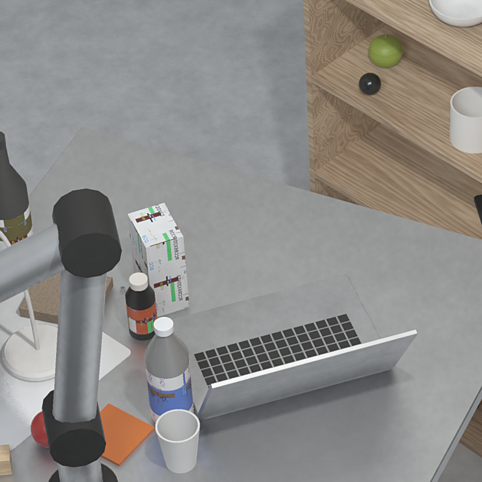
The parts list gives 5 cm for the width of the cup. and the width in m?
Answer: The span of the cup from edge to edge is 0.05 meters.
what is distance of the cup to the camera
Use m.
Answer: The cup has a depth from the camera of 3.02 meters.
